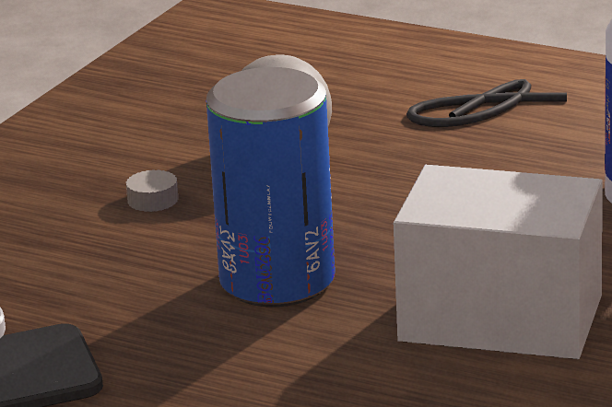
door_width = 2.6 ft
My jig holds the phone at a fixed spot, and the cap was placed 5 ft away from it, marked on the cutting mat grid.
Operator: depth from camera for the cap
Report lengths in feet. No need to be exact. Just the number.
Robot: 5
